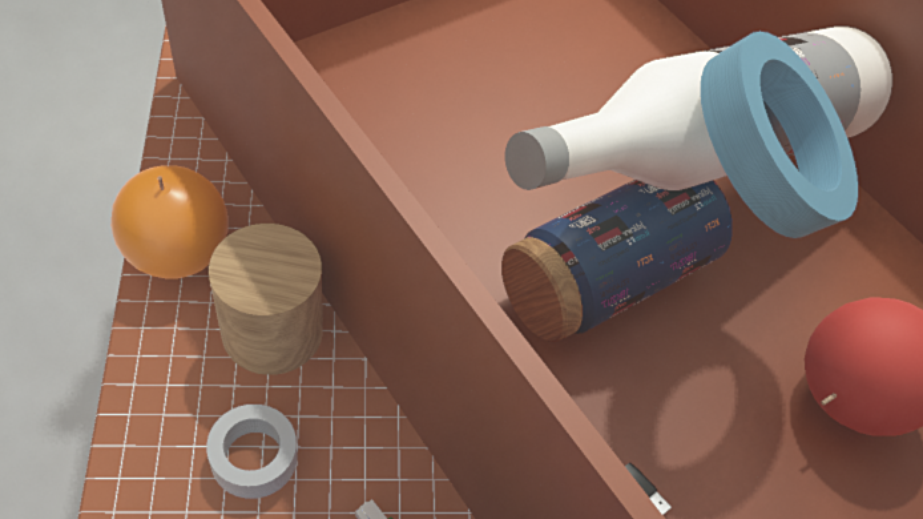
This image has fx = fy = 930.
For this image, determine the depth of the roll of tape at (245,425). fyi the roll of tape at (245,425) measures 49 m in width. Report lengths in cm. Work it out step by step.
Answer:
49 m can't be right, so I'll go by the picture.
True size ~ 4.9 cm
Edges: (209, 462), (295, 440)
Size in the image = sqrt((295 - 209)**2 + (462 - 440)**2) = 89 px
Depth = focal length * true size / size in the image = 930 * 4.9 / 89 = 51.2 cm
